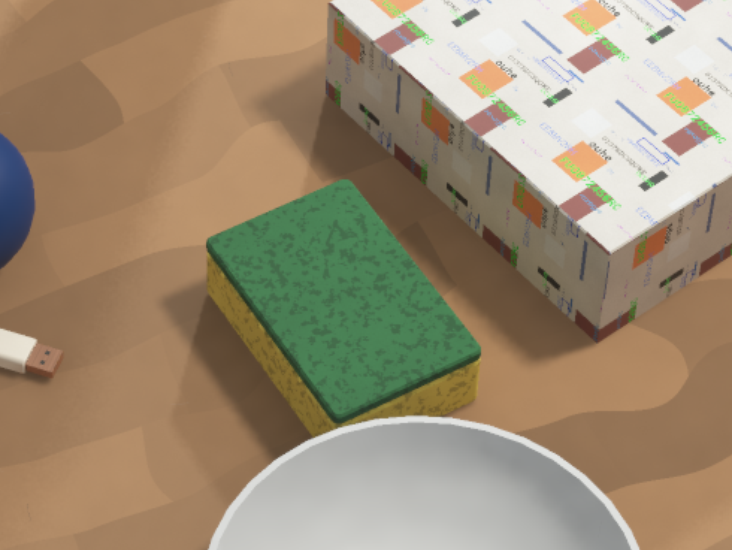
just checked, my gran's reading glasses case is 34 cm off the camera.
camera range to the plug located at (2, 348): 130 cm.
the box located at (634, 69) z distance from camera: 134 cm.
